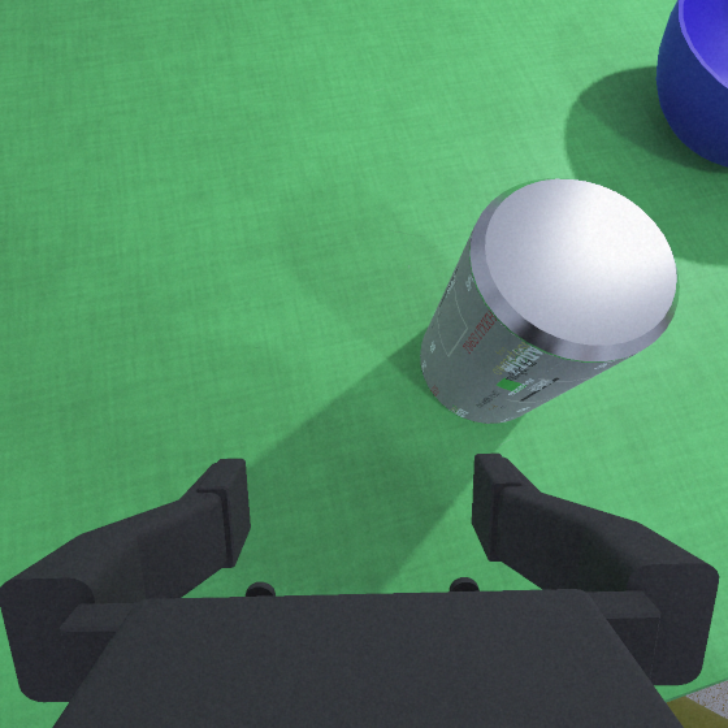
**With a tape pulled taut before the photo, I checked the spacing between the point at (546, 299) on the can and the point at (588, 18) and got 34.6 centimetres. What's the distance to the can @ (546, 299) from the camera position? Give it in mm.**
That's 129 mm.

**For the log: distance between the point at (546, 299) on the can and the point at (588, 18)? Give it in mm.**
Straight line: 346 mm.

